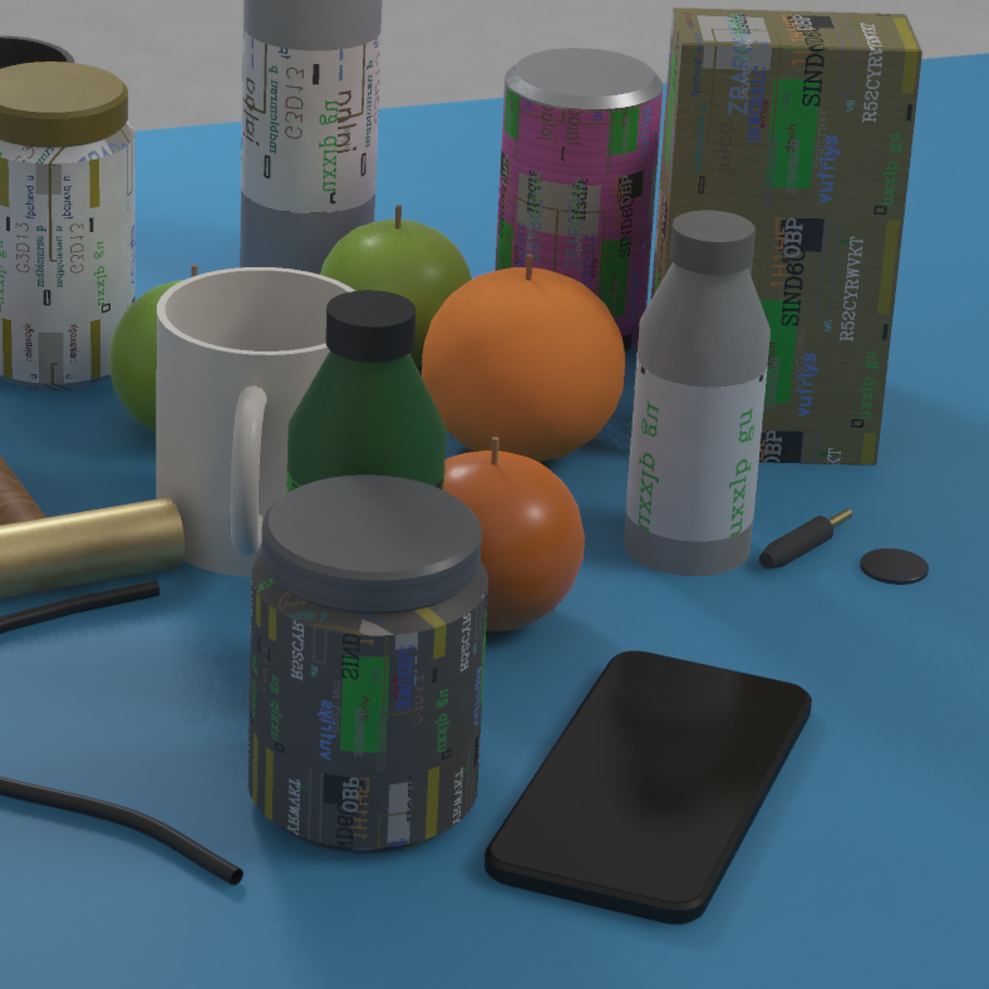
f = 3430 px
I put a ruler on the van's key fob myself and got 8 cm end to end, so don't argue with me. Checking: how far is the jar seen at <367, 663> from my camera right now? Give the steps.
True size: about 12.3 cm
Endpoints: (364, 852), (371, 476)
Size in the image = sqrt((371 - 364)^2 + (852 - 476)^2) = 376 px
Distance from the camera = focal length * true size / size in the image = 3430 * 12.3 / 376 = 112.2 cm
